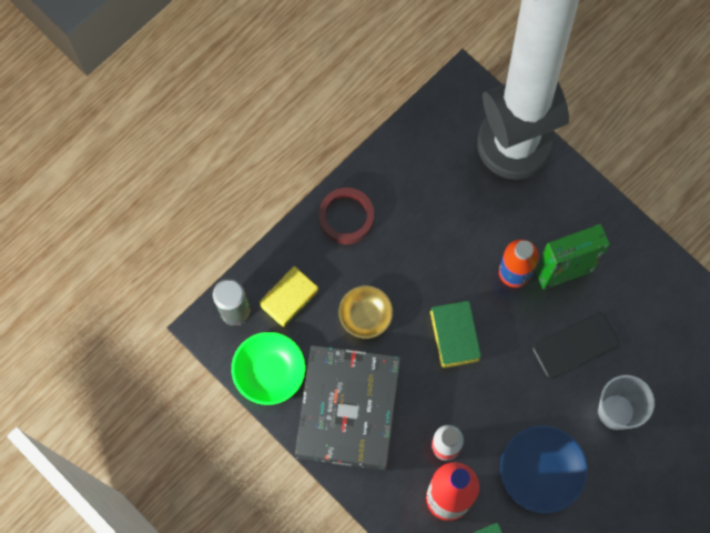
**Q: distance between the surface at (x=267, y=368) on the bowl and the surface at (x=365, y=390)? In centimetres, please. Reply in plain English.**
Going straight from the surface at (x=267, y=368) on the bowl to the surface at (x=365, y=390) covers 19 centimetres.

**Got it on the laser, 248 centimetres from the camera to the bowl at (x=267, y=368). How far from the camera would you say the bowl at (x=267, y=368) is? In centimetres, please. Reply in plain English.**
The z-distance from the camera to the bowl at (x=267, y=368) is 248 centimetres.

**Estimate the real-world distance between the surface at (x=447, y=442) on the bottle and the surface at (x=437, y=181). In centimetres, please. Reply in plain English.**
Straight-line distance, the surface at (x=447, y=442) on the bottle to the surface at (x=437, y=181): 51 centimetres.

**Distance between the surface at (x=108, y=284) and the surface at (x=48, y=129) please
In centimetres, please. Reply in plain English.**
The straight-line distance between the surface at (x=108, y=284) and the surface at (x=48, y=129) is 44 centimetres.

